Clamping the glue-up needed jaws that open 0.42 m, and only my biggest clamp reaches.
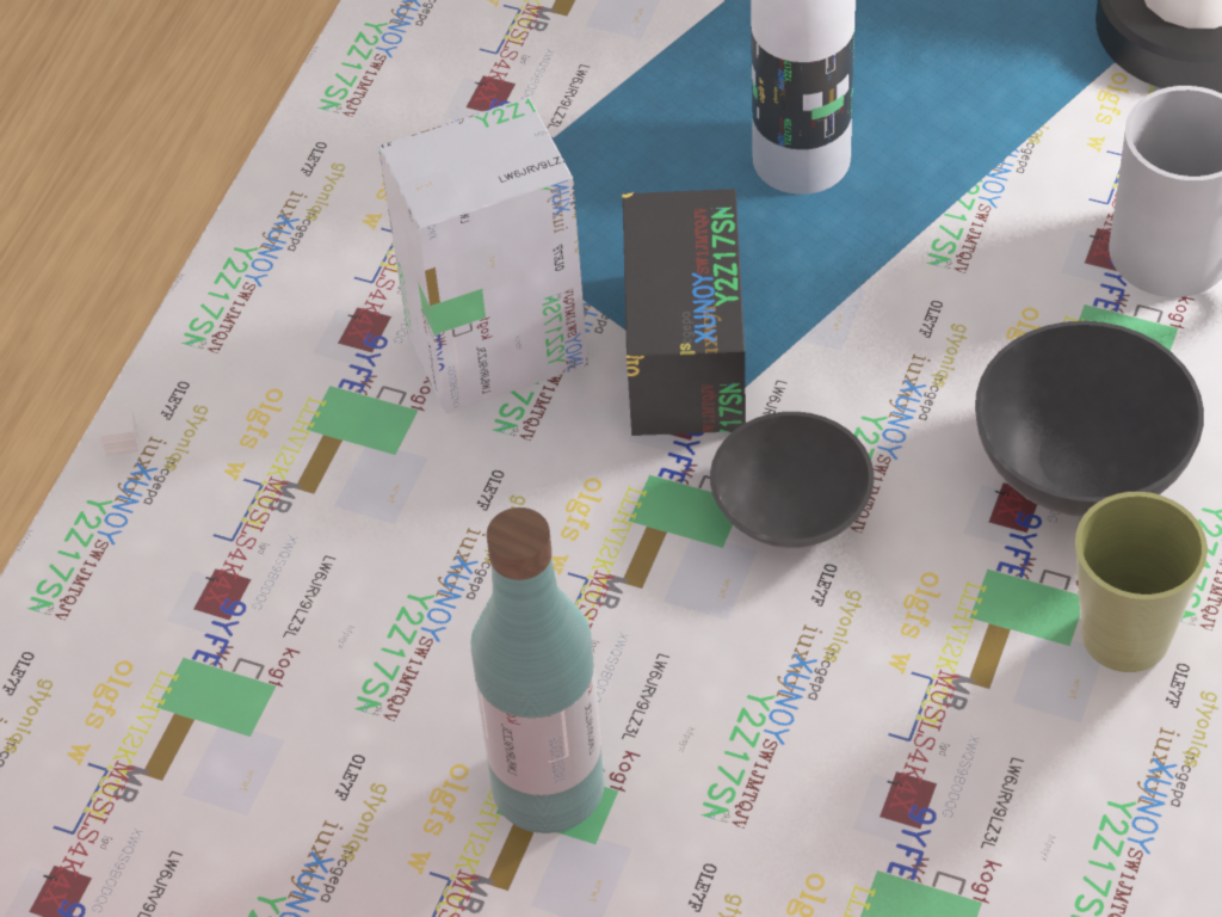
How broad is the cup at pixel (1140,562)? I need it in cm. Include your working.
Depth ≈ 157.2 cm
Edge pixels: (1078, 582), (1197, 582)
Span in pixels = 1197 - 1078 = 119 px
Focal length ≈ 3040 px
Real span = depth * span in pixels / focal length = 157.2 * 119 / 3040 = 6.2 cm
